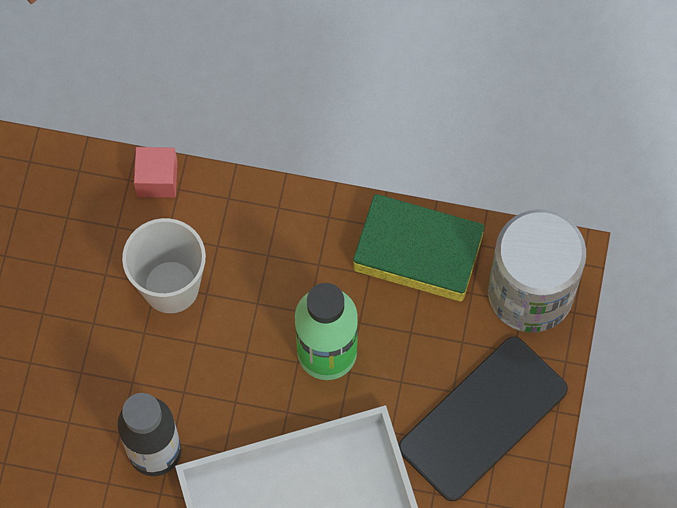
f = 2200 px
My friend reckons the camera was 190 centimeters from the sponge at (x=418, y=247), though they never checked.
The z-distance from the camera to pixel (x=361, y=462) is 184 centimeters.
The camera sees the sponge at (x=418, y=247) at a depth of 187 centimeters.
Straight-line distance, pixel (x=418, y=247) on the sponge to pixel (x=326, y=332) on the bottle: 15 centimeters.
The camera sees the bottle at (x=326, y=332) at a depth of 176 centimeters.
